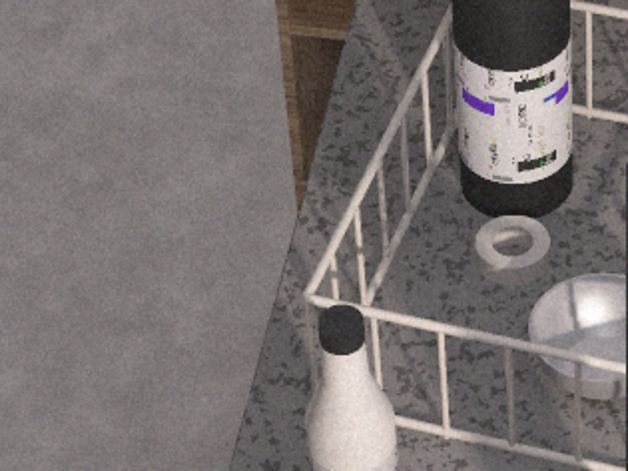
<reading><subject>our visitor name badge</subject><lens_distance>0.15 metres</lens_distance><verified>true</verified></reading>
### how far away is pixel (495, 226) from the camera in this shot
about 2.37 metres

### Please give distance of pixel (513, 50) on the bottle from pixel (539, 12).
about 0.04 metres

